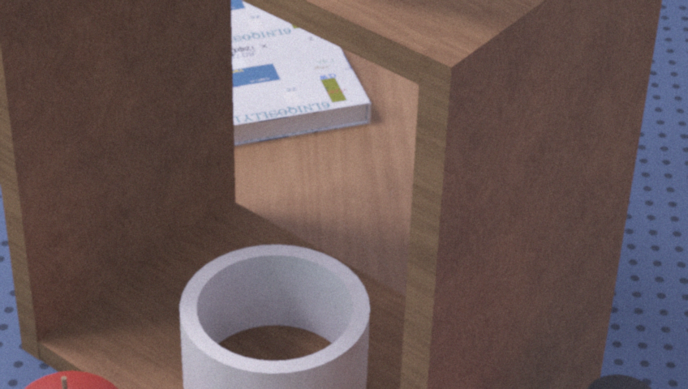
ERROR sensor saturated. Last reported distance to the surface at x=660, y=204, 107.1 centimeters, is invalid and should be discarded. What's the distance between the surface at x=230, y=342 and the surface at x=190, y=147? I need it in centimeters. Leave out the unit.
10.9

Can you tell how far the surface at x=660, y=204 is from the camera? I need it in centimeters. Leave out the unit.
99.3

